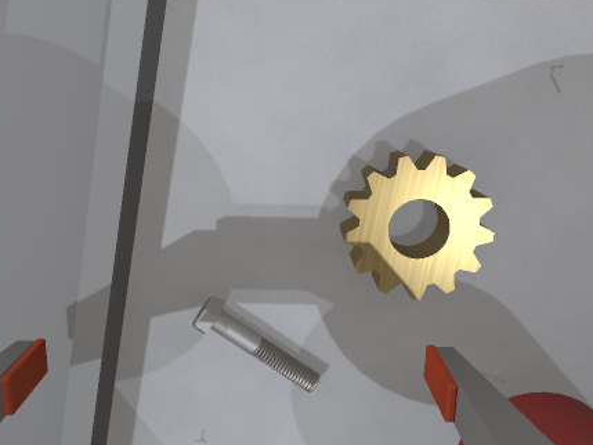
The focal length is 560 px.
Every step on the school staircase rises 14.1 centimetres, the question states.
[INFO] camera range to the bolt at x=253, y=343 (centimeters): 14.7
